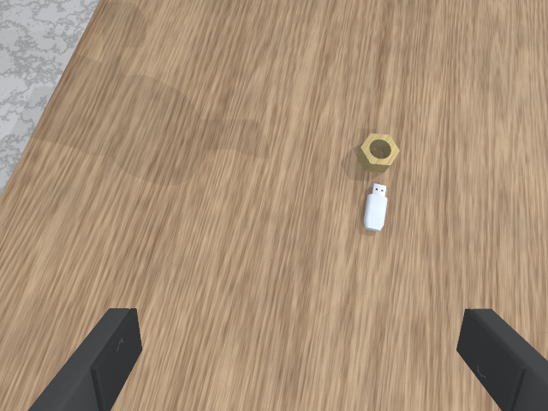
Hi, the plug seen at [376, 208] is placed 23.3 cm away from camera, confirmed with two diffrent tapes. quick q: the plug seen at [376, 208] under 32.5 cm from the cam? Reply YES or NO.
YES
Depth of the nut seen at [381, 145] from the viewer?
It's 24.9 cm away.
